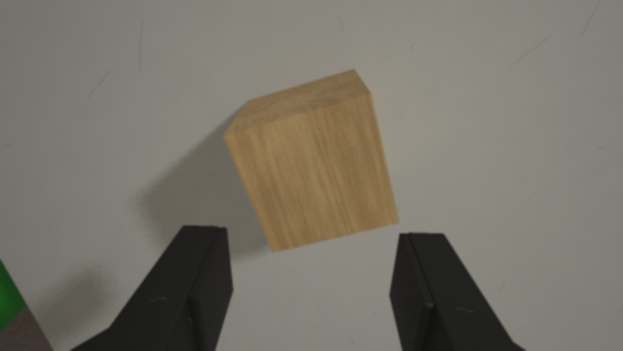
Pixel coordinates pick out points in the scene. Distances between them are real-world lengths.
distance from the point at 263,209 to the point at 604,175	148 mm.
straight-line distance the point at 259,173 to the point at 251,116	19 mm.
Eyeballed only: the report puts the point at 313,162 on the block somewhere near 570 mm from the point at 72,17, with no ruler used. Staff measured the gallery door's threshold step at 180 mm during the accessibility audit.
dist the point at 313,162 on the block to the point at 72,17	103 mm.
